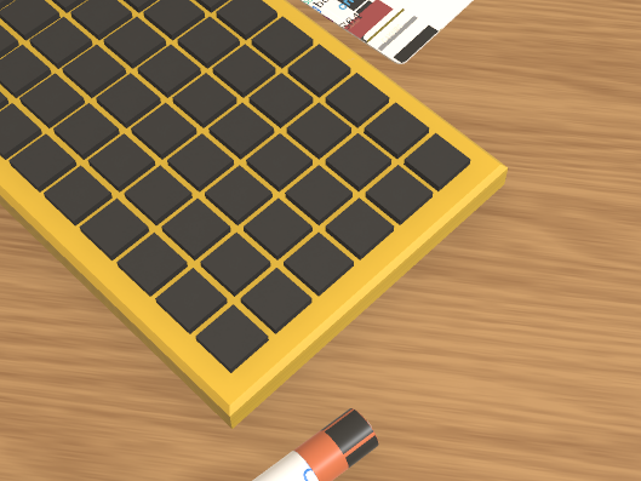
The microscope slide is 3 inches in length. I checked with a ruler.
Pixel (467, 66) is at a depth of 16.9 inches.
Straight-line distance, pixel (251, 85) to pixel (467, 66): 3.3 inches.
